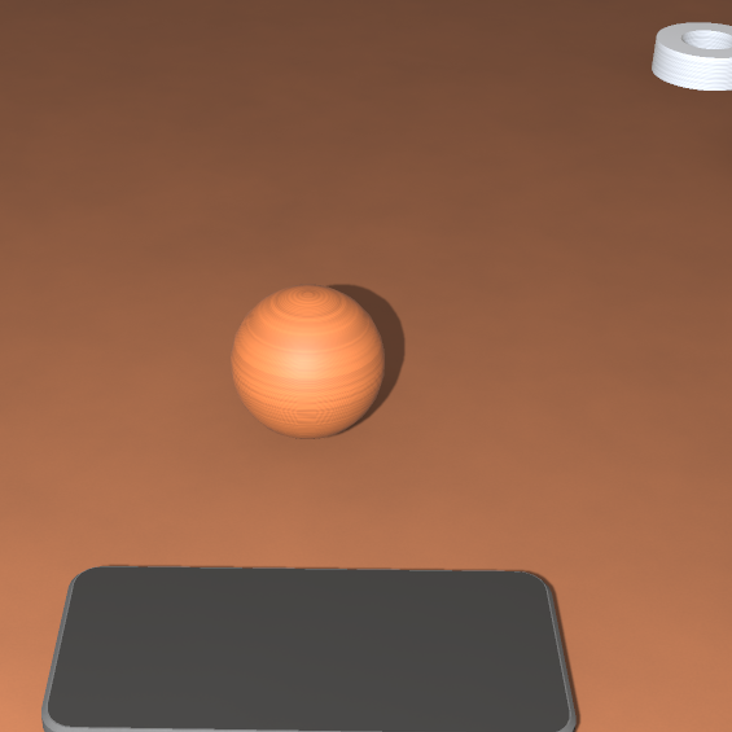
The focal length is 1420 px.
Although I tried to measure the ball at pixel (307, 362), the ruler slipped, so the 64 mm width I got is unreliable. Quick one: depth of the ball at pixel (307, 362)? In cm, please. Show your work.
Physical size ≈ 5.5 cm
Edges: (231, 361), (384, 361)
Size in pixels = 384 - 231 = 153 px
Depth = focal length * physical size / size in pixels = 1420 * 5.5 / 153 = 51.0 cm
